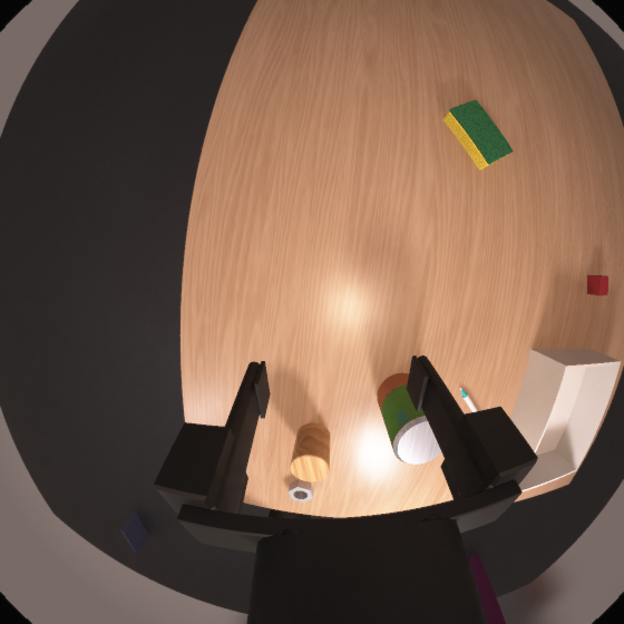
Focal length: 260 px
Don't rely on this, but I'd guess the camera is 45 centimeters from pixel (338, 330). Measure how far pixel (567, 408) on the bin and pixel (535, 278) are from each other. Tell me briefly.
Taking depth into account, pixel (567, 408) on the bin and pixel (535, 278) are 31.3 centimeters apart.
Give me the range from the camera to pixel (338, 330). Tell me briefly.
The range from the camera to pixel (338, 330) is 33.9 centimeters.
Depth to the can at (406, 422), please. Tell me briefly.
The camera sees the can at (406, 422) at a depth of 23.2 centimeters.
